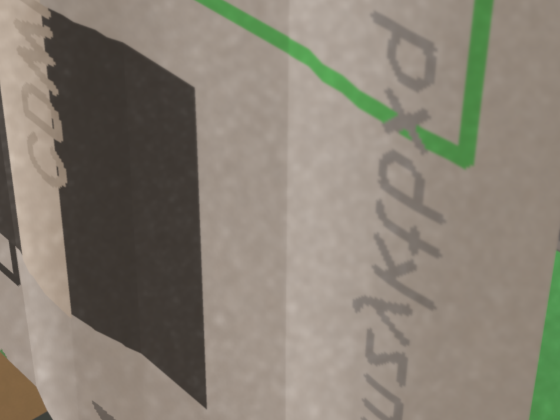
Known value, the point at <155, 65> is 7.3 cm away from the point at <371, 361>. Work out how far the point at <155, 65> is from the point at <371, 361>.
As the crow flies, the point at <155, 65> to the point at <371, 361> is 7.3 cm.
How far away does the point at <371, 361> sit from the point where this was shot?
The camera is separated from the point at <371, 361> by 23.8 cm.
